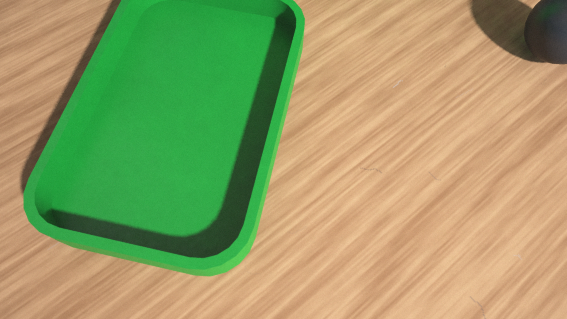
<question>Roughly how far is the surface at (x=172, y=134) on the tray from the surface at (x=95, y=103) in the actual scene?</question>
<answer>4.7 cm</answer>
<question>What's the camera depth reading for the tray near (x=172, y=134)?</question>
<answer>22.1 cm</answer>
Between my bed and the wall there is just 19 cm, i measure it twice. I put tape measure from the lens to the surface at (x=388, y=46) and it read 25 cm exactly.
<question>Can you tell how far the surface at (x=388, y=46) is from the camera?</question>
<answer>25 cm</answer>
